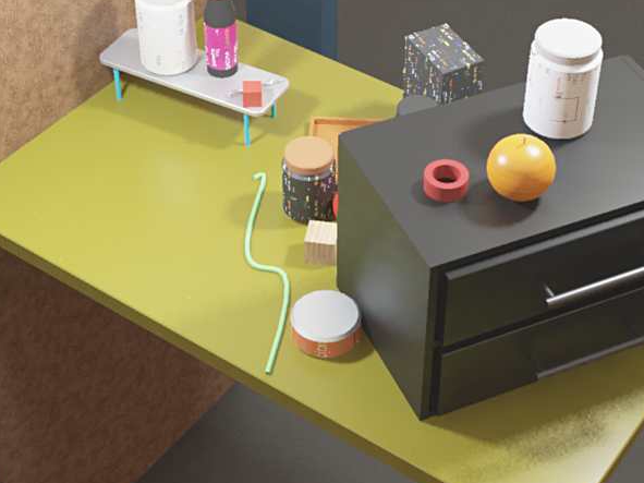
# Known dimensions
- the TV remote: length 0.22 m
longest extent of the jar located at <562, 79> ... 0.13 m.
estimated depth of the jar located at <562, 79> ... 1.56 m.
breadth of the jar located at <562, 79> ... 0.07 m.
